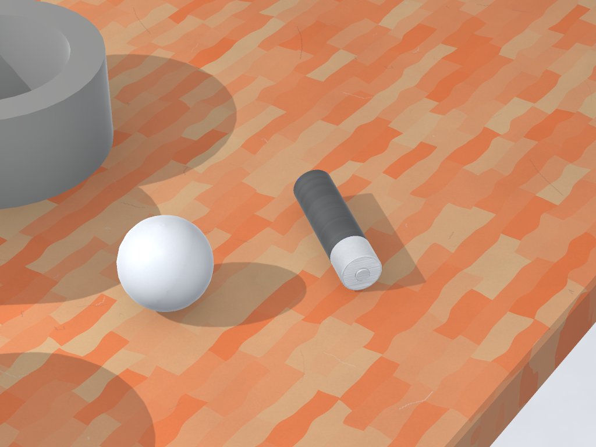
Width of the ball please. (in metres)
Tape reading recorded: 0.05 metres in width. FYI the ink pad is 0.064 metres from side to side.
0.05 metres
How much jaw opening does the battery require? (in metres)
Approx. 0.023 metres
